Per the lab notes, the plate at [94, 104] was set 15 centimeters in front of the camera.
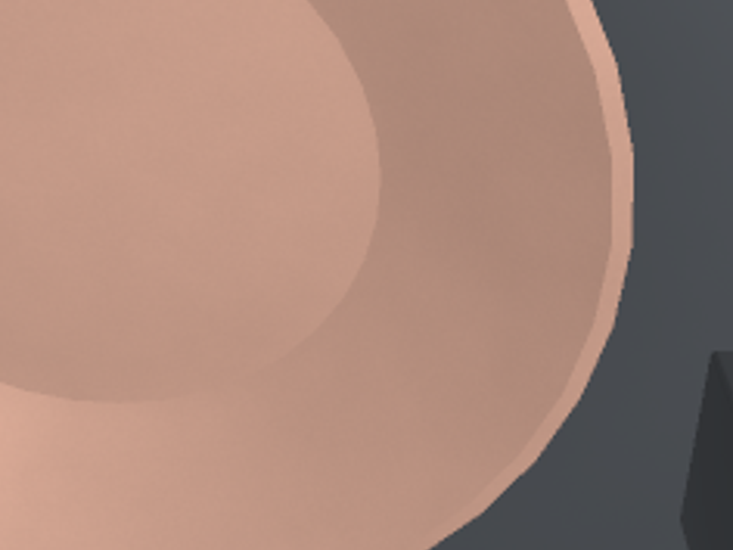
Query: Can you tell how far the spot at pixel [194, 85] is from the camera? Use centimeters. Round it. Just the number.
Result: 15
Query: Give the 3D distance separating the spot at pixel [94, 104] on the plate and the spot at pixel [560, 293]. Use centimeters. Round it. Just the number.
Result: 7
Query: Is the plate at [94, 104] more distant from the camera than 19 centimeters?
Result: No.
